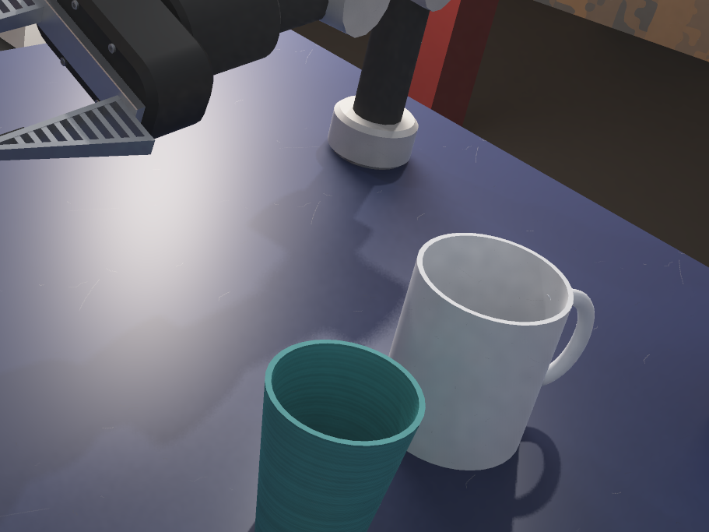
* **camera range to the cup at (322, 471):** 0.527 meters.
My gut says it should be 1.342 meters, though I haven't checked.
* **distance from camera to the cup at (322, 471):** 0.527 meters.
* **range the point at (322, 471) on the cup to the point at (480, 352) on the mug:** 0.132 meters.
